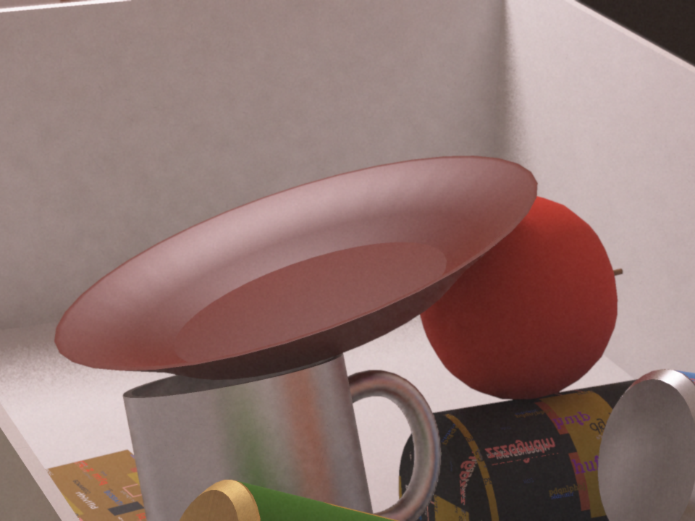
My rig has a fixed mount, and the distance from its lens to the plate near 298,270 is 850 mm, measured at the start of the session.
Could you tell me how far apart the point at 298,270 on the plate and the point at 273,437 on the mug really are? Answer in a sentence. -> The straight-line distance between the point at 298,270 on the plate and the point at 273,437 on the mug is 124 mm.
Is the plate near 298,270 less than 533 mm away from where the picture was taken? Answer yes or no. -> no
